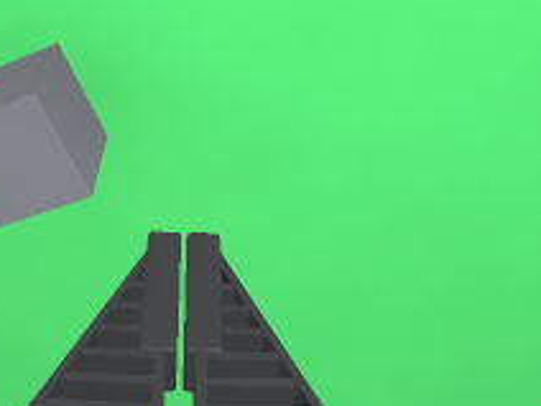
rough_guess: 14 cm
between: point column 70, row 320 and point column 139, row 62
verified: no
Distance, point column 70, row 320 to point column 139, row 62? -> 10.6 cm
